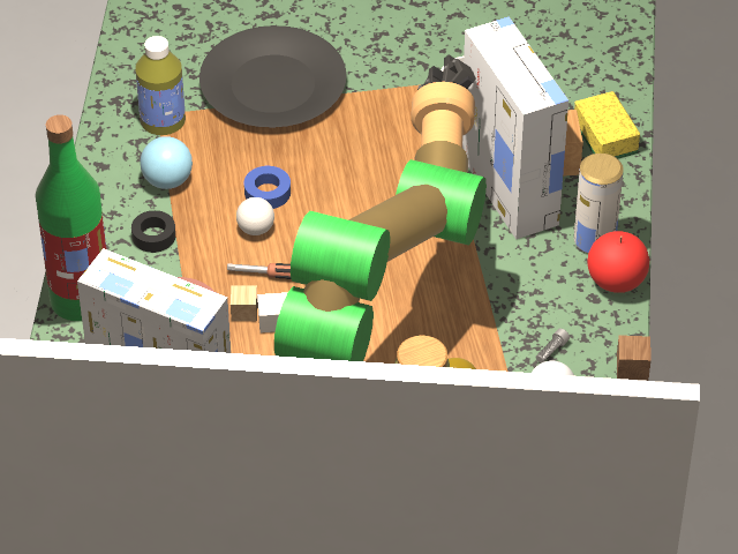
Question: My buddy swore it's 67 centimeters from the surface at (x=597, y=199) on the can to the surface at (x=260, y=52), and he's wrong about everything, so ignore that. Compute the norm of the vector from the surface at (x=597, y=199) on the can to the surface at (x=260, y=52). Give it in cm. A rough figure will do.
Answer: 57

